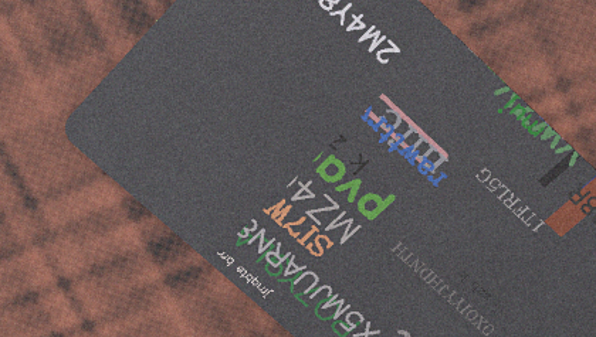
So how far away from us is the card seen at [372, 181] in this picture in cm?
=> Roughly 17.7 centimeters from the viewpoint.
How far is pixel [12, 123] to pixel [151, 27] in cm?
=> Roughly 2.9 centimeters.
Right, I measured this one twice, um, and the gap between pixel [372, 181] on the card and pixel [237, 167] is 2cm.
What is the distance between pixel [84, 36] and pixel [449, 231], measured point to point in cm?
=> Straight line: 6.1 centimeters.
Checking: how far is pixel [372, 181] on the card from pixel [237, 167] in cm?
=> 2 centimeters, going by the figure you gave.
